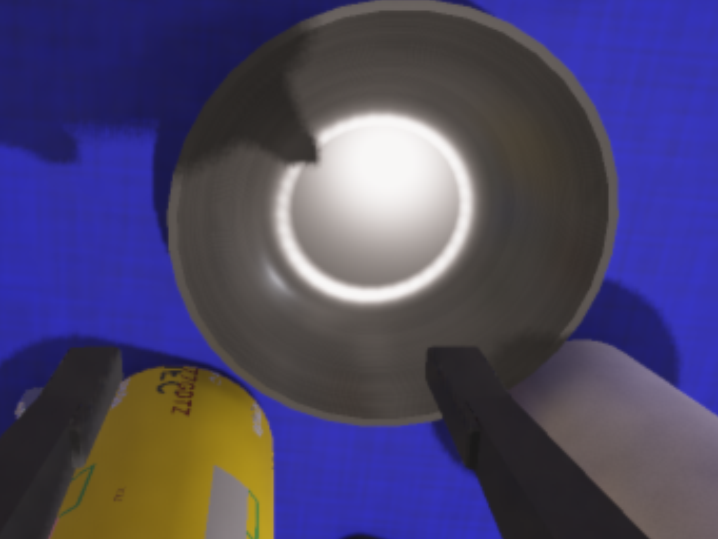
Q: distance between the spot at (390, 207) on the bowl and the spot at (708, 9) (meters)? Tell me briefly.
Approximately 0.122 m.
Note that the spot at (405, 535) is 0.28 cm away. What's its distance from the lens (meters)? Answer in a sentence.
It looks closer to 0.283 m, so I'd double-check that 0.28 cm.
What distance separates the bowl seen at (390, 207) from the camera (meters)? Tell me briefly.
Roughly 0.222 m from the viewpoint.
